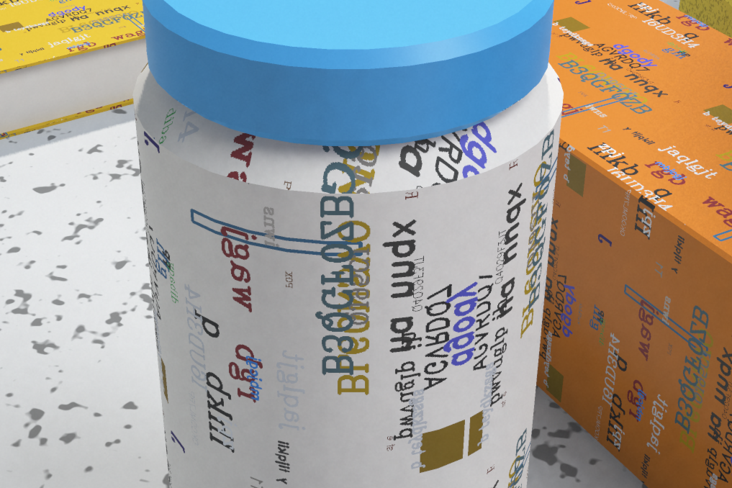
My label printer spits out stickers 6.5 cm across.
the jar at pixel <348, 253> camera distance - 20.3 cm.
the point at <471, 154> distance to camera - 20.3 cm.
